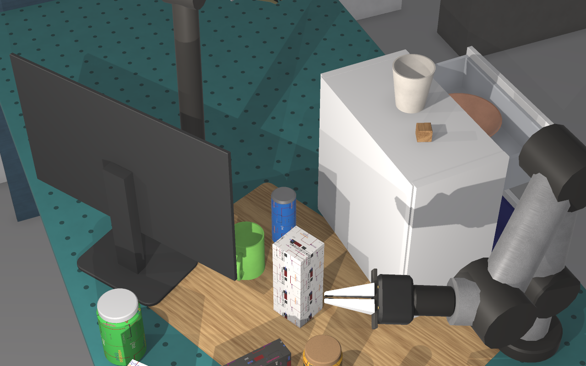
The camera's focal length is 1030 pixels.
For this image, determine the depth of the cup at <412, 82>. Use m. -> 1.92 m from the camera.
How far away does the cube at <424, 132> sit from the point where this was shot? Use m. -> 1.91 m.
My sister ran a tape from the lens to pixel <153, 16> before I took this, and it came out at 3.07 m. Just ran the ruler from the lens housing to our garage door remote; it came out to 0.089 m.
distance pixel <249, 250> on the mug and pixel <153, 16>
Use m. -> It comes to 1.11 m.
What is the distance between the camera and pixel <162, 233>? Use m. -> The camera is 2.18 m from pixel <162, 233>.
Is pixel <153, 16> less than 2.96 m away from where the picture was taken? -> No.
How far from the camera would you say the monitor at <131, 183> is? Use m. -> That's 2.12 m.
